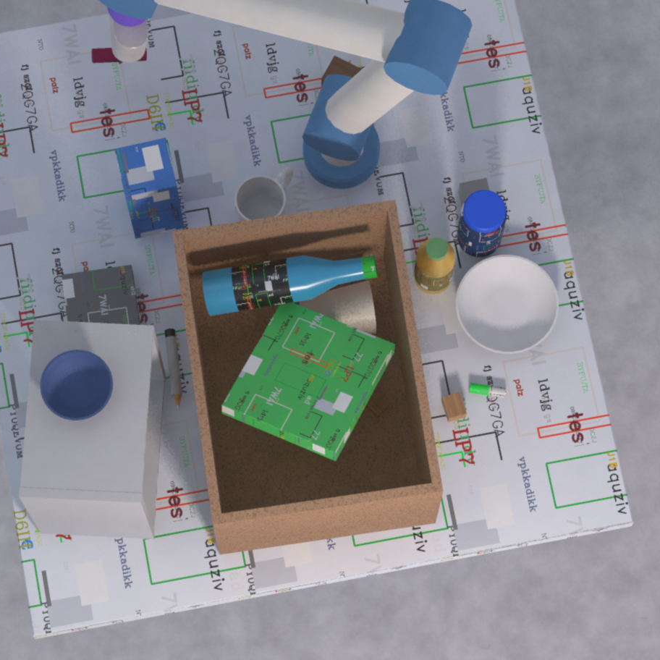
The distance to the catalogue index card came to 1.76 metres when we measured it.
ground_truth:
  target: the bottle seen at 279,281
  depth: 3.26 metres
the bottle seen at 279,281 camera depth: 3.26 metres
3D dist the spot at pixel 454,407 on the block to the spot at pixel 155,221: 0.49 metres
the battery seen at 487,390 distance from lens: 3.41 metres
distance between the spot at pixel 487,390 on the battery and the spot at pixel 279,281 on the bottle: 0.36 metres
